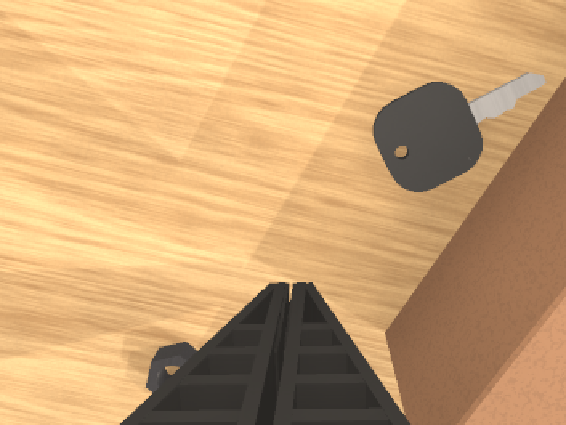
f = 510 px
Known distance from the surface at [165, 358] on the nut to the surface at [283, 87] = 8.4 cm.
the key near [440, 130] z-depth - 13.3 cm
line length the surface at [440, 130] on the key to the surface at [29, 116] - 10.9 cm
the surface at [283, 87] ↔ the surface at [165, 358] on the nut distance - 8.4 cm
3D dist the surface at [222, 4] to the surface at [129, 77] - 3.1 cm
